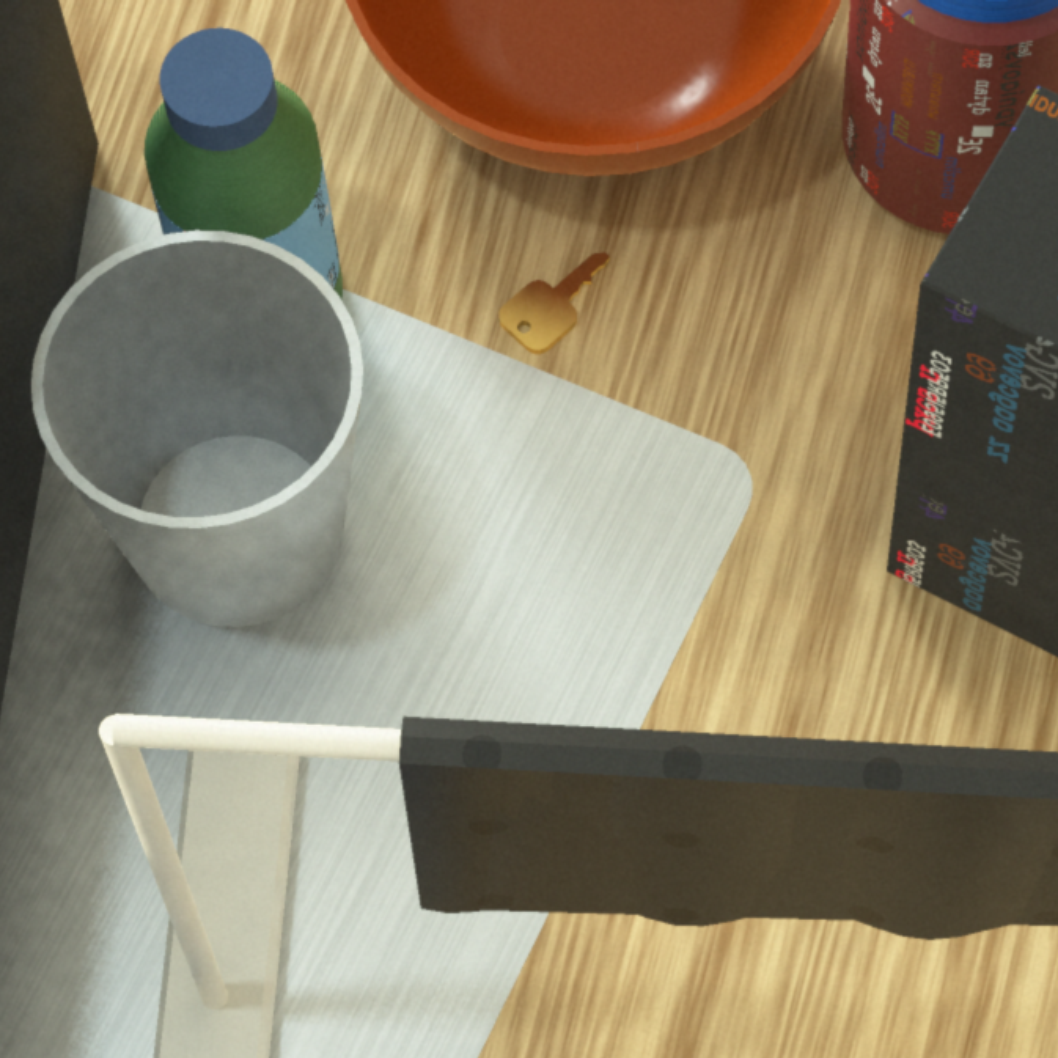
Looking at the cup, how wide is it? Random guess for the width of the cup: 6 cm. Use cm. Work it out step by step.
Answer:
Distance from the camera ≈ 102.9 cm
Edge pixels: (93, 513), (352, 321)
Size in pixels = sqrt((352 - 93)^2 + (513 - 321)^2) = 322 px
Focal length ≈ 3930 px
Physical size = distance from the camera * size in pixels / focal length = 102.9 * 322 / 3930 = 8.4 cm
